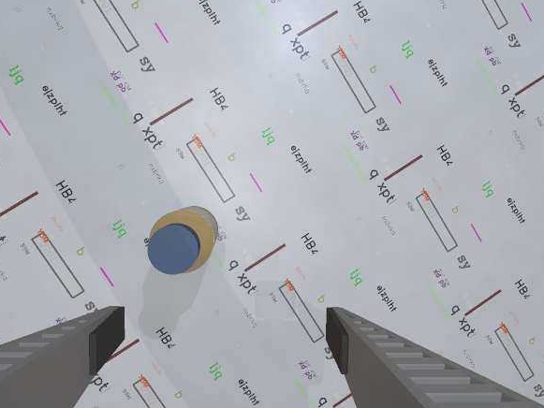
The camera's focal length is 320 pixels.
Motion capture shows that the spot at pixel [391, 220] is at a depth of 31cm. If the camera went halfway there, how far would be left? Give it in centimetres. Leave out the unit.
15.5
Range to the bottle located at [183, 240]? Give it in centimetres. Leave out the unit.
19.2
